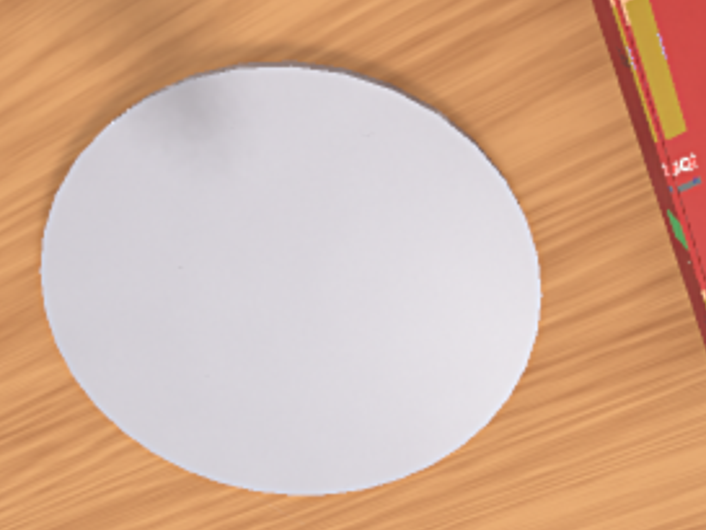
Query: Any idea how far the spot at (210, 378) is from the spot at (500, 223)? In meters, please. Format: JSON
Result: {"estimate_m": 0.066}
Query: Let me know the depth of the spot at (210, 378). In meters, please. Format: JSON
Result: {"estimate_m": 0.143}
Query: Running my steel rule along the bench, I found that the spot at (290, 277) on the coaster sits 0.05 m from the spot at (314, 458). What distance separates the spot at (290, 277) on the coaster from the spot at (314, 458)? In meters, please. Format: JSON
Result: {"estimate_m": 0.05}
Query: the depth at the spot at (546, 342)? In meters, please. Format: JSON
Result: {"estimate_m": 0.153}
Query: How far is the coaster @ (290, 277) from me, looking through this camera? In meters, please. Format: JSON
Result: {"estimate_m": 0.142}
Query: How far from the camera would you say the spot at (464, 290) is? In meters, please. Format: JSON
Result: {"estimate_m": 0.142}
